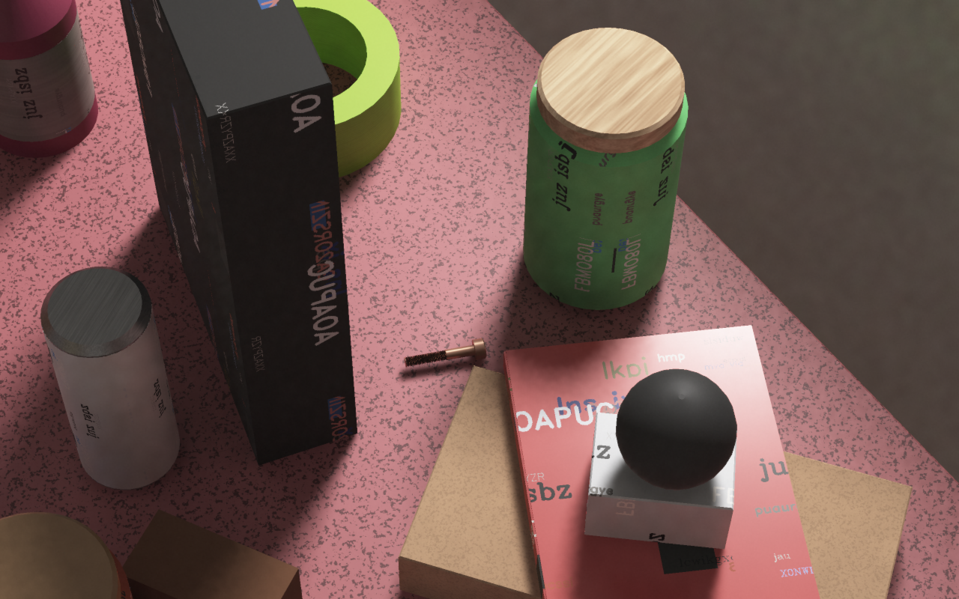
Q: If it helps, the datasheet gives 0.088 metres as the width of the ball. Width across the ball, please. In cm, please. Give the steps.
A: True span = 8.8 cm (your figure)
There's nothing to calculate: the width is 8.8 cm.
